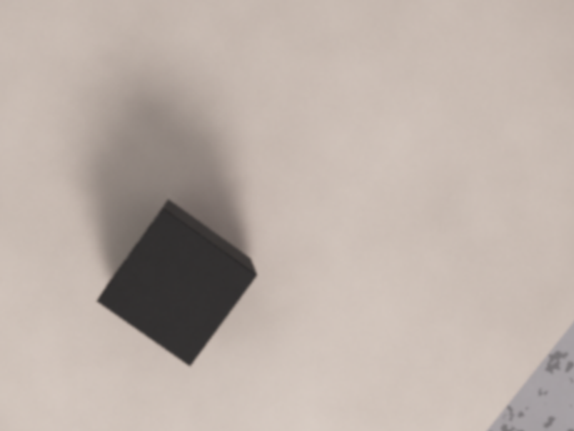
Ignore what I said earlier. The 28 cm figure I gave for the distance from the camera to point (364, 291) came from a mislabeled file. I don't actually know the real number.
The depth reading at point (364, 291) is 34 cm.
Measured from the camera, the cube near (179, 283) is 29 cm away.
